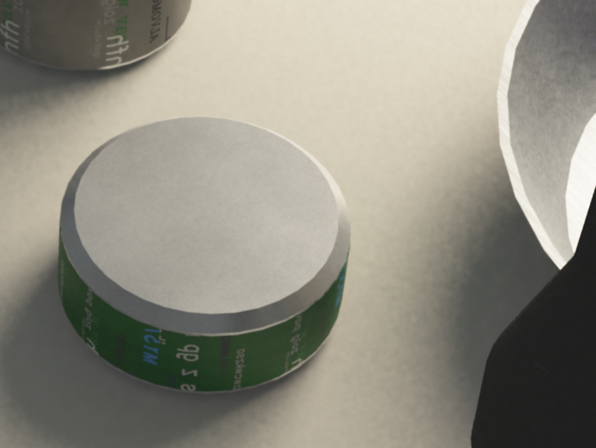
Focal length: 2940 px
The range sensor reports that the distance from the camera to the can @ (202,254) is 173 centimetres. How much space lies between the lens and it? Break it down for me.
Distance from the camera = 173.0 cm (given)
No estimate is needed, so the answer is 173.0 cm.
